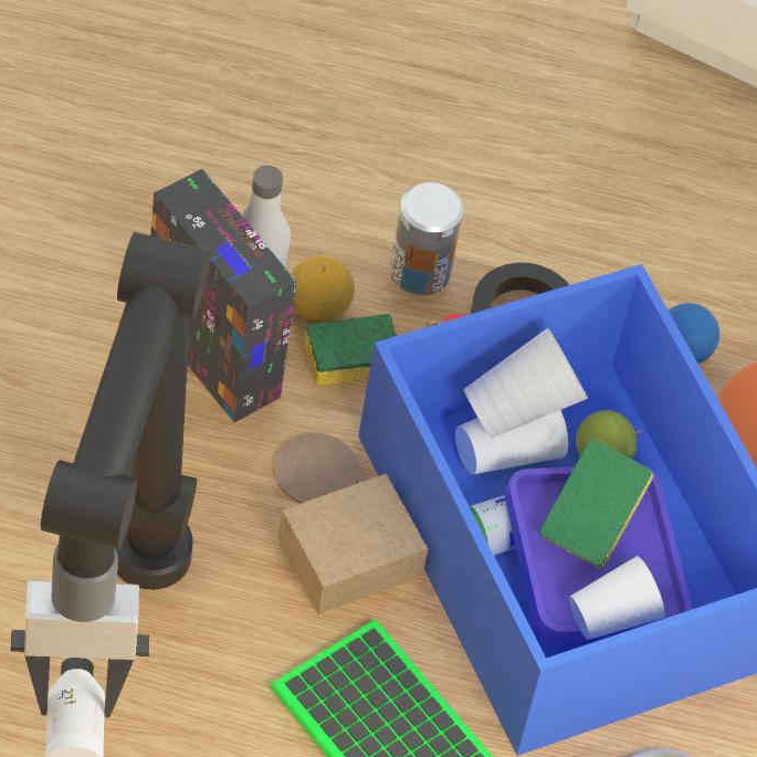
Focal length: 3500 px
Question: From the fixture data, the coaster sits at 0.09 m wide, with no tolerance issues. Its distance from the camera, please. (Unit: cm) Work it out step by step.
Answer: Physical span = 9.0 cm, as given
Edges: (275, 478), (352, 450)
Span in the image = sqrt((352 - 275)^2 + (478 - 450)^2) = 82 px
Distance = focal length * physical span / span in the image = 3500 * 9.0 / 82 = 384.1 cm
